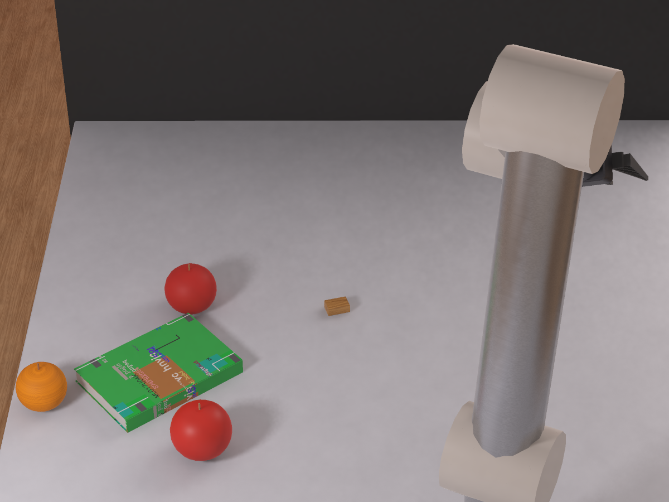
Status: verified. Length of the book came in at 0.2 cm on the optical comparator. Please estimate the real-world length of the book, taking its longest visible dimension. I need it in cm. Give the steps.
0.2 cm can't be right, so I'll go by the picture.
Depth ~ 224.8 cm
Edges: (97, 402), (218, 339)
Size in the image = sqrt((218 - 97)**2 + (402 - 339)**2) = 136 px
Focal length ~ 1590 px
Actual size = depth * size in the image / focal length = 224.8 * 136 / 1590 = 19.2 cm
